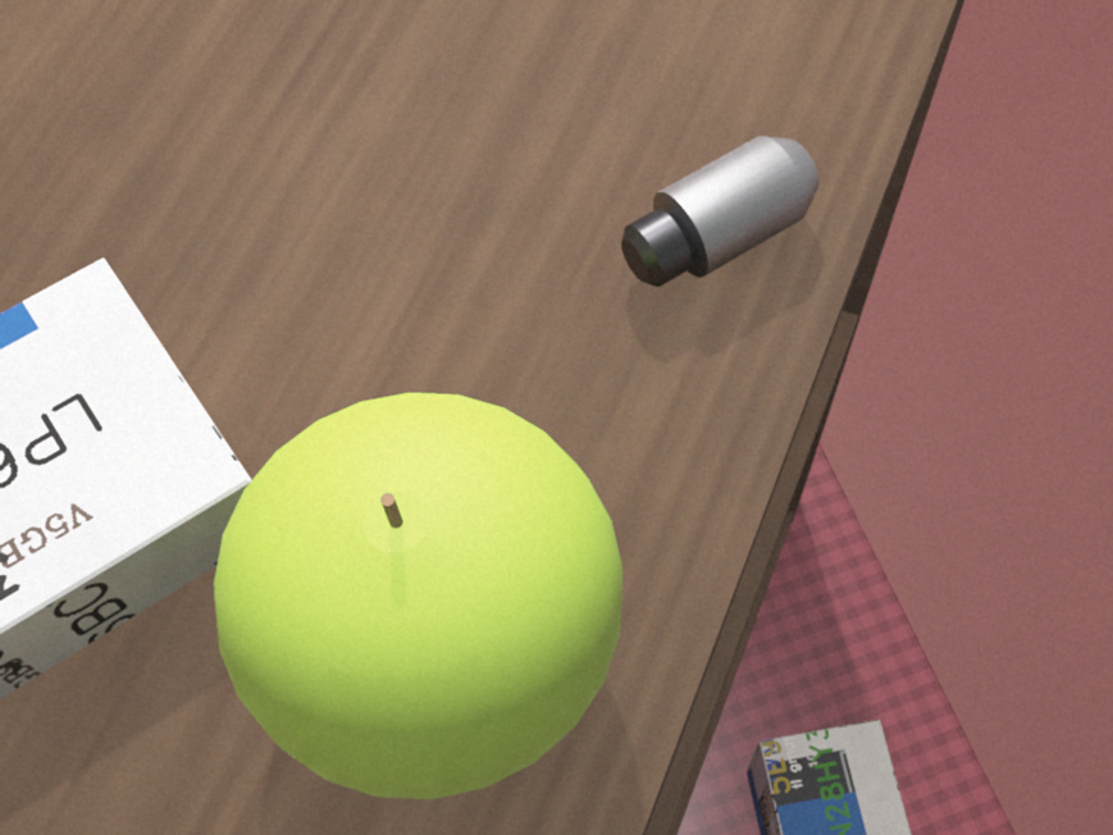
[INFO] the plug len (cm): 5.3
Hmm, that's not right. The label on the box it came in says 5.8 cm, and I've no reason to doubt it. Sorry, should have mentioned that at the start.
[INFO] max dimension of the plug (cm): 5.8
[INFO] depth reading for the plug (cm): 35.4
